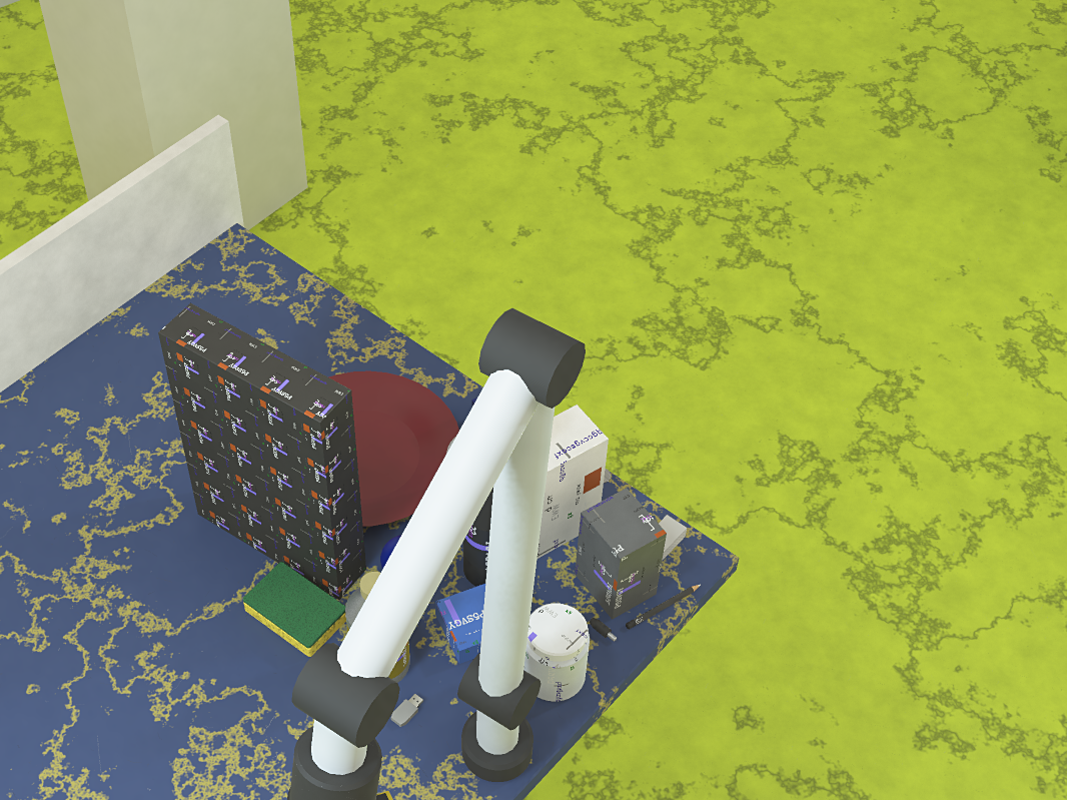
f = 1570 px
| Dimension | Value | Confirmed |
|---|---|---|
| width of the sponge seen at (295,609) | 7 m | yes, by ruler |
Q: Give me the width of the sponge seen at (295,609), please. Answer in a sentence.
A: Roughly 7 cm. The 7 m figure must have the wrong number or unit.
